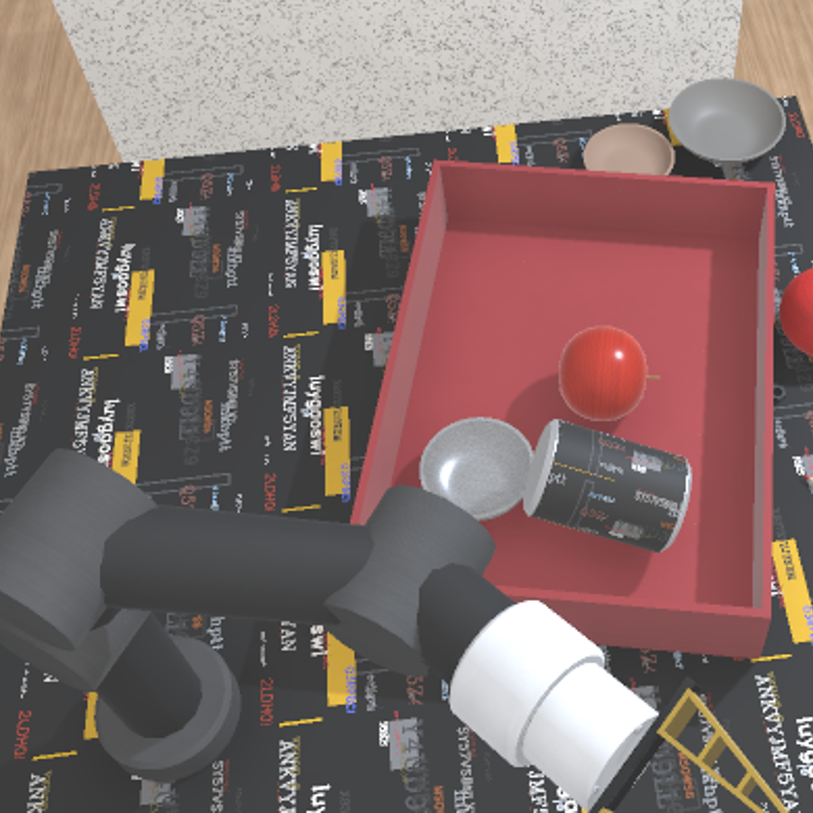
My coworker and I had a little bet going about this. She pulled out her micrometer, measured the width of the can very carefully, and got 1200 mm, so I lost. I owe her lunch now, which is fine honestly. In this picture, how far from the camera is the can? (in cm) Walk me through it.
1200 mm can't be right, so I'll go by the picture.
Real span ≈ 7.2 cm
Edges: (594, 535), (622, 439)
Span in pixels = √((622 − 594)² + (535 − 439)²) = 100 px
Focal length ≈ 1240 px
Distance from the camera = focal length × real span ÷ span in pixels = 1240 × 7.2 ÷ 100 = 89.3 cm
